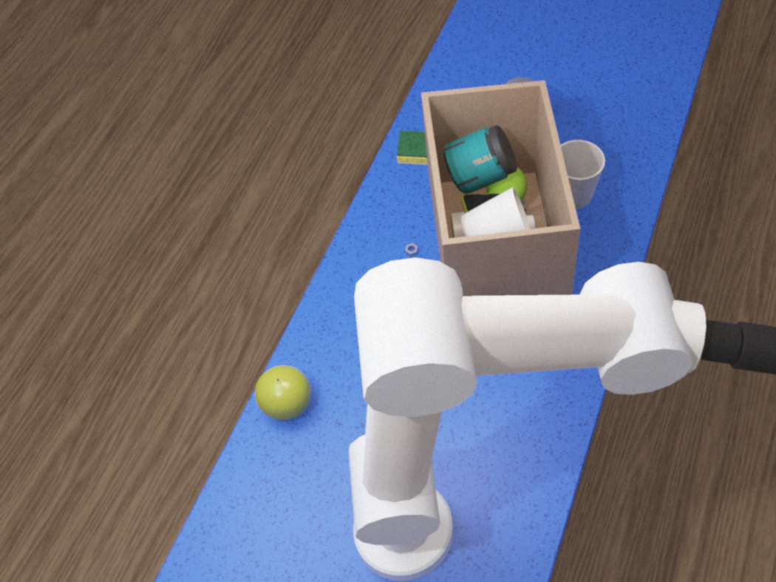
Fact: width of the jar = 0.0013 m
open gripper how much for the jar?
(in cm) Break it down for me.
0.0013 m can't be right, so I'll go by the picture.
Distance: about 154.4 cm
Edges: (448, 173), (511, 146)
Apparent size = sqrt((511 - 448)^2 + (173 - 146)^2) = 69 px
Focal length: about 960 px
True size = distance * apparent size / focal length = 154.4 * 69 / 960 = 11.1 cm
